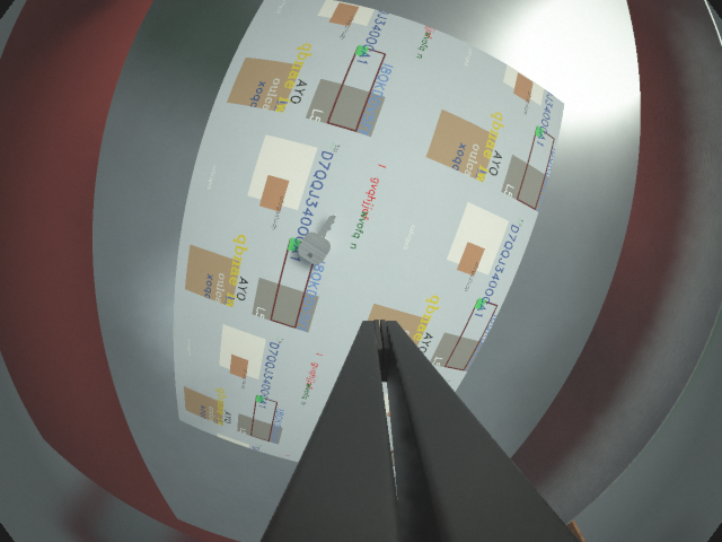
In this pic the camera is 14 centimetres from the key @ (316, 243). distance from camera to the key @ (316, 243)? 14 centimetres
